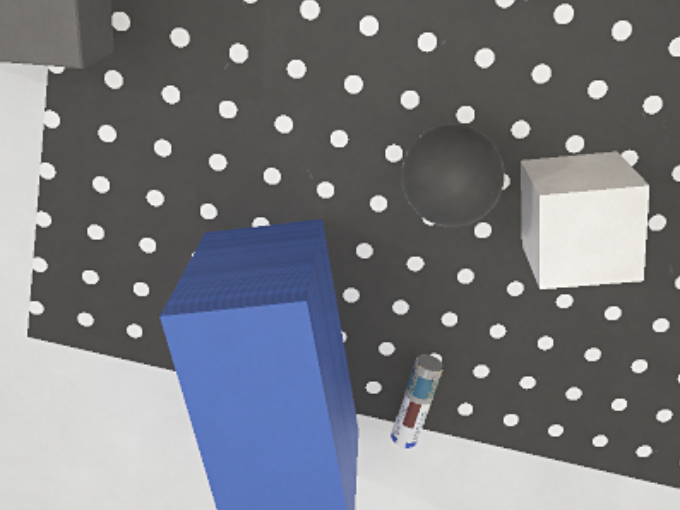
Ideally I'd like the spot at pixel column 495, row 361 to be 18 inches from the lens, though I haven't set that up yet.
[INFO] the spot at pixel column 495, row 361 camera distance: 14 inches.
